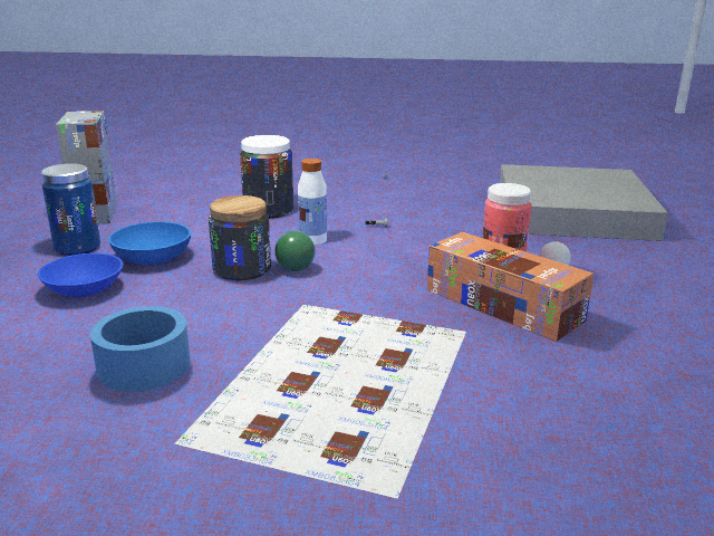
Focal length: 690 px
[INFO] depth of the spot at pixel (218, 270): 94.7 centimeters
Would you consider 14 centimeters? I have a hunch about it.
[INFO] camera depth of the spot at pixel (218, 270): 94.7 centimeters
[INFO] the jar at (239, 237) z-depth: 91.6 centimeters
